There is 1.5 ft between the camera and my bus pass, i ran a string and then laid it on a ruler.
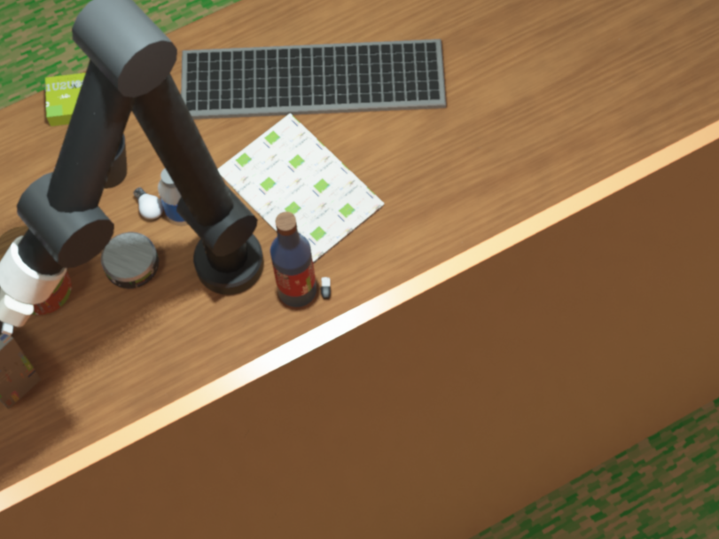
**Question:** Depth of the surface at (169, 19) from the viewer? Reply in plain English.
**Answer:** Approximately 11.4 ft.

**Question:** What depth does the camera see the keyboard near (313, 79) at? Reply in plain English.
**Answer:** I'd say 7.4 ft.

